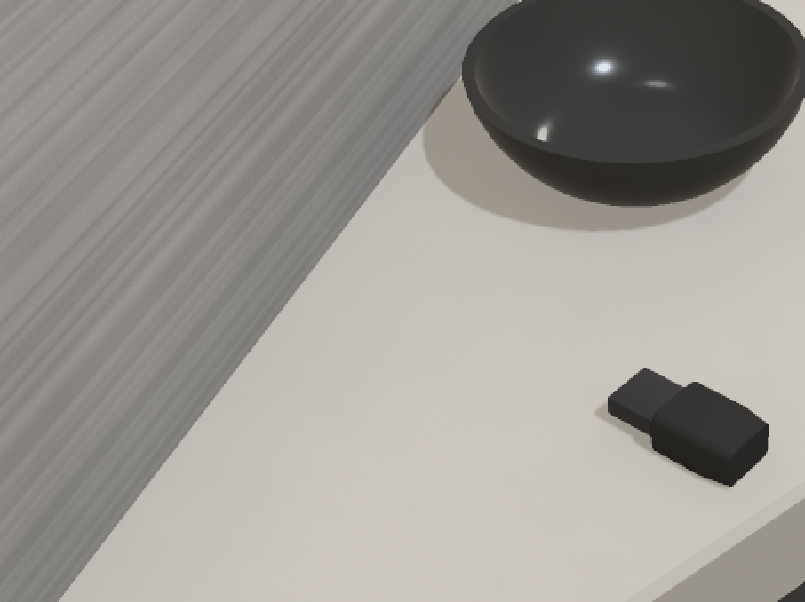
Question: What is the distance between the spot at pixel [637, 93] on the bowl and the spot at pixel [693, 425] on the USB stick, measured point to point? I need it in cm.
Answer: 12.7

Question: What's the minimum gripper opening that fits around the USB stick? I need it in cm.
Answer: 1.6

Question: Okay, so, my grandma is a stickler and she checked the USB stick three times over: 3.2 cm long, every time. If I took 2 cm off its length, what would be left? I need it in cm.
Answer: 1.2

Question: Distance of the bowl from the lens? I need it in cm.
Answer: 44.1

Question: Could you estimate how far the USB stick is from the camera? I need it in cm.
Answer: 34.4

